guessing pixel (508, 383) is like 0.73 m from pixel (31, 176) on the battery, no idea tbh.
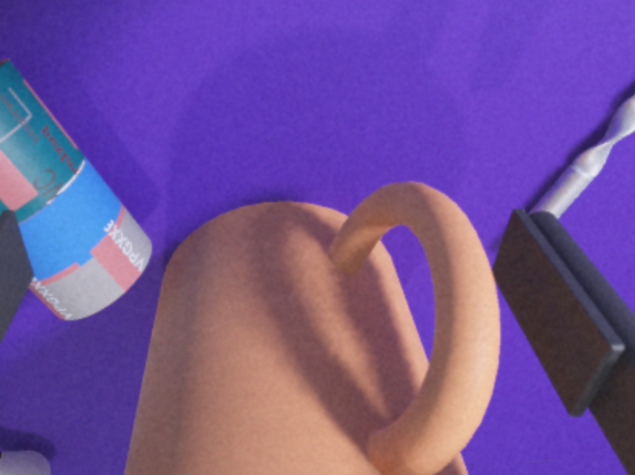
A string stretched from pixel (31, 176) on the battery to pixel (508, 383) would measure 0.19 m.
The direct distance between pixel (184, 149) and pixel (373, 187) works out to 0.056 m.
